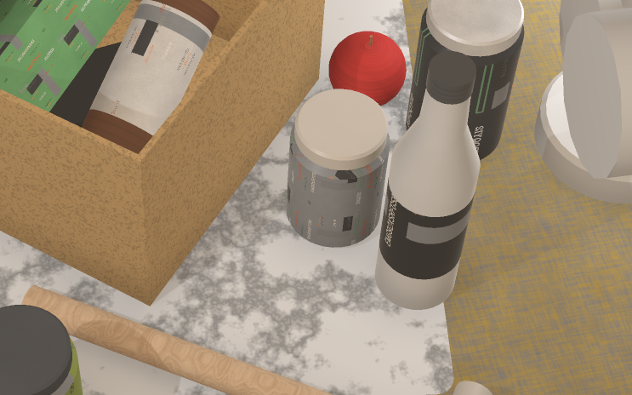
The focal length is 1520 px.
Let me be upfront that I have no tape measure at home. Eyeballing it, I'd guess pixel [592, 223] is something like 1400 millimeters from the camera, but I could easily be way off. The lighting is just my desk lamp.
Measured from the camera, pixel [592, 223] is 1182 millimeters away.
